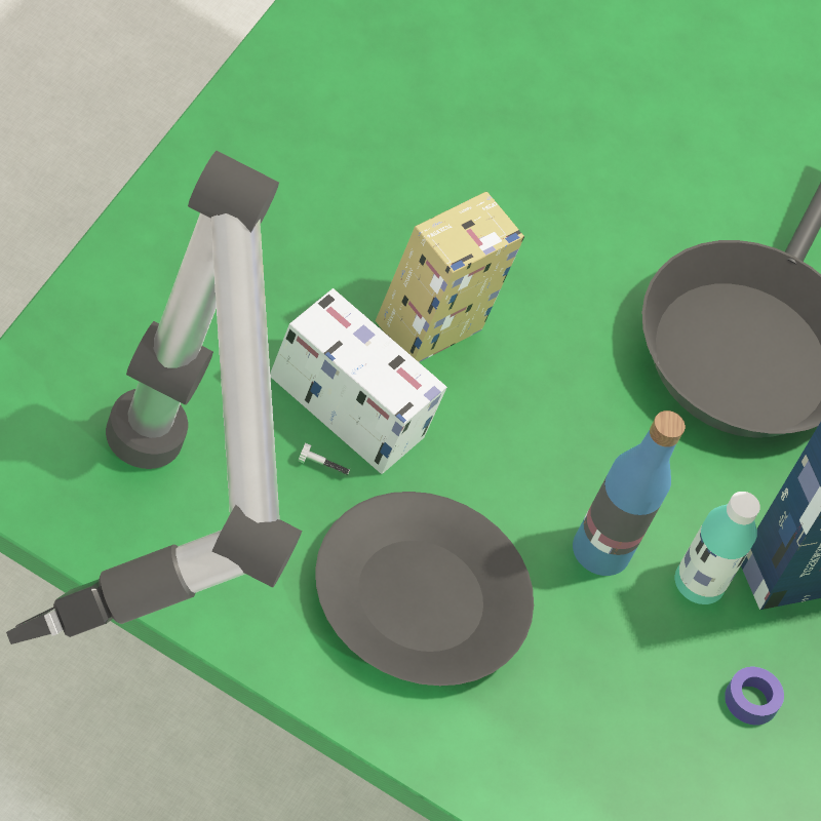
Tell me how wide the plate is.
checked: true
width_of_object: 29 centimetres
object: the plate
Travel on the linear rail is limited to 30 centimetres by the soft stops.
29 centimetres
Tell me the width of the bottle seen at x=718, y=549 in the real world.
7 centimetres
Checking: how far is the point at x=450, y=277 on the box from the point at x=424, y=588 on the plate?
41 centimetres
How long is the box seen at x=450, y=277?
25 centimetres
